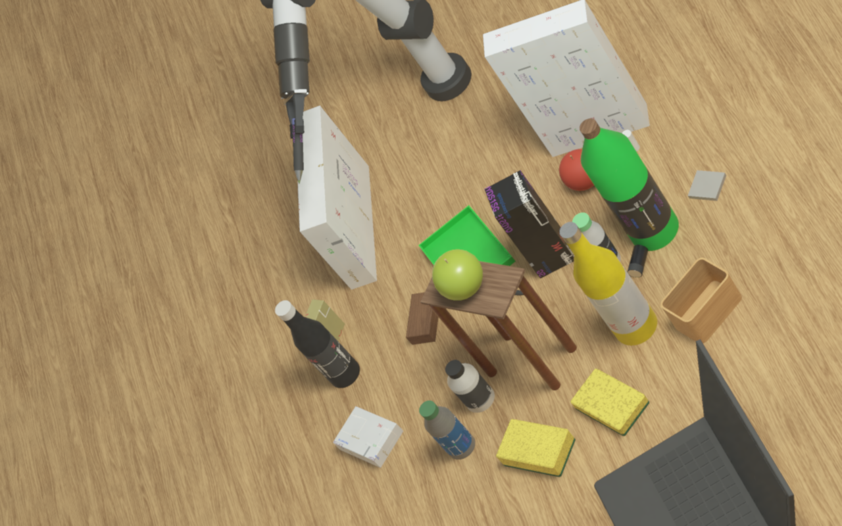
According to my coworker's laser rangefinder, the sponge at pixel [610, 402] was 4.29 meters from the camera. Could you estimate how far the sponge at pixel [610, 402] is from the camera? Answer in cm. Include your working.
Distance from the camera = 429.0 cm (your figure)
There's nothing to calculate: the depth is 429.0 cm.
